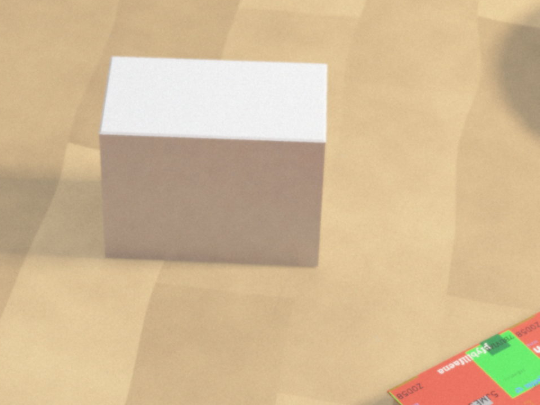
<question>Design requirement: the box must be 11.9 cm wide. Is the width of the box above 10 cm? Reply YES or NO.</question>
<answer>NO</answer>
